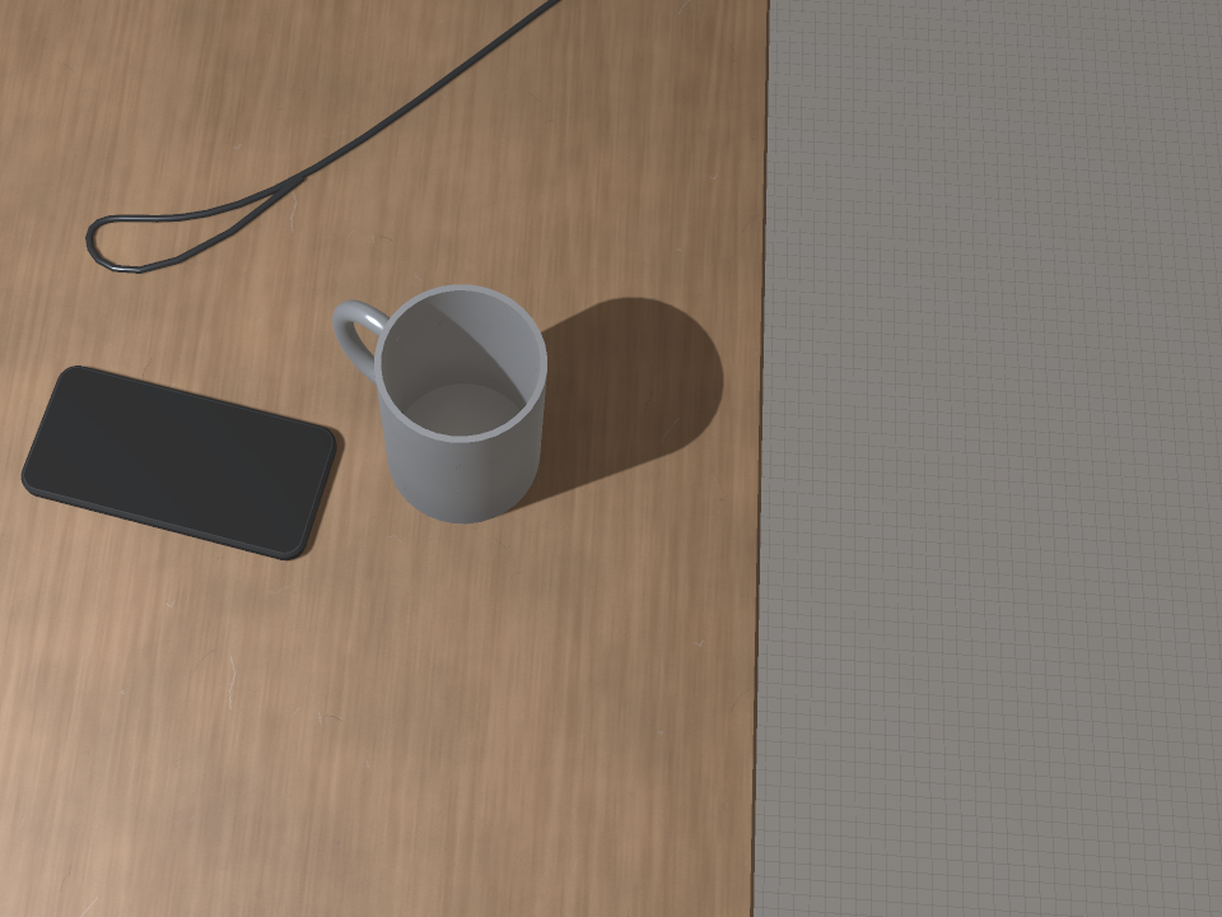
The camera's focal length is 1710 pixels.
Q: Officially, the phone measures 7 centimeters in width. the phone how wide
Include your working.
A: Actual span ≈ 7.0 cm (your figure)
So the width is 7.0 cm.
